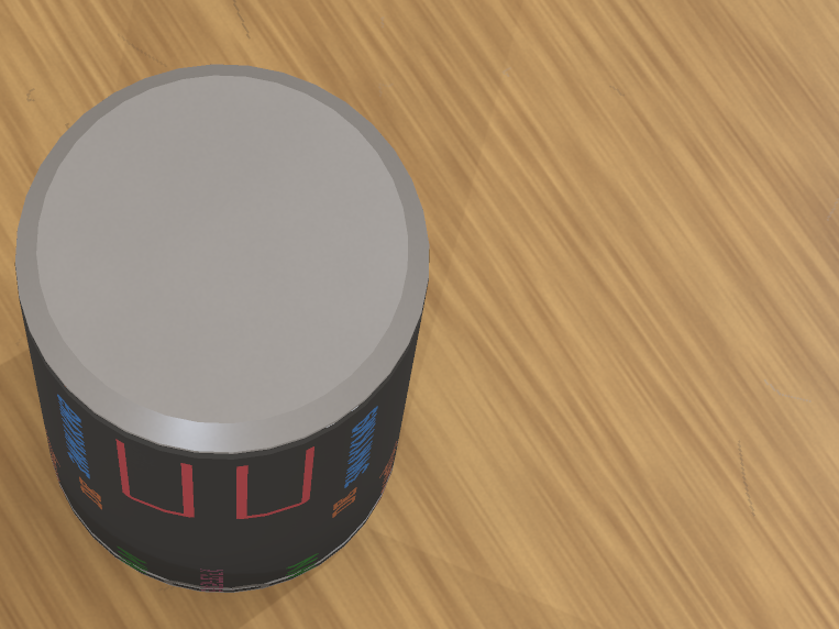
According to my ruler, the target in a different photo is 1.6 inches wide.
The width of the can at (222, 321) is 2.8 inches.
